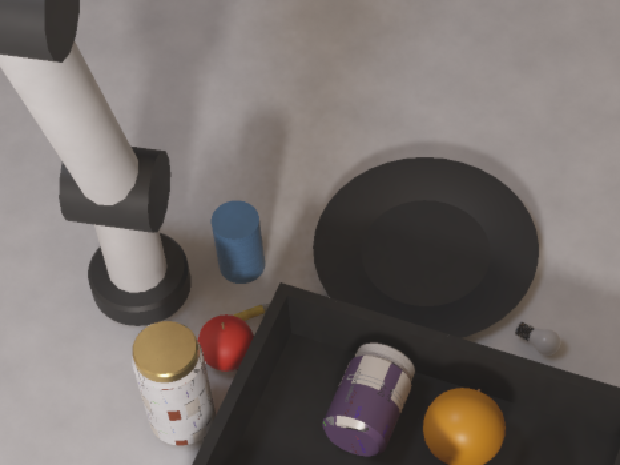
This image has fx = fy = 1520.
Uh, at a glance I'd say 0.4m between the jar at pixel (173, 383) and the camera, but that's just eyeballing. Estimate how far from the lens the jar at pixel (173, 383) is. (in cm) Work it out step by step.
Real span ~ 6.6 cm
Opposite edges: (140, 391), (206, 375)
Span in the image = sqrt((206 - 140)**2 + (391 - 375)**2) = 68 px
Depth = focal length * real span / span in the image = 1520 * 6.6 / 68 = 147.5 cm
